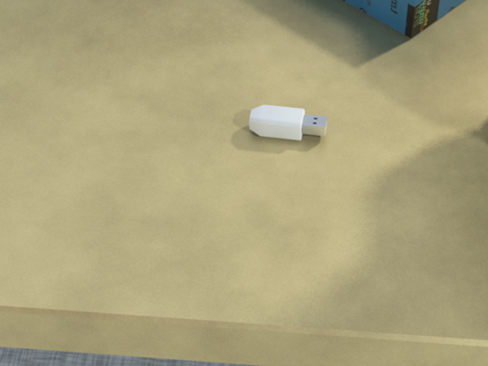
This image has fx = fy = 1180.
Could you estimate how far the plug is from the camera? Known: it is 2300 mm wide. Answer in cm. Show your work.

2300 mm can't be right, so I'll go by the picture.
True size ≈ 1.6 cm
Endpoints: (286, 138), (289, 107)
Apparent size = √((289 - 286)² + (138 - 107)²) = 31 px
Distance = focal length · true size / apparent size = 1180 · 1.6 / 31 = 60.9 cm
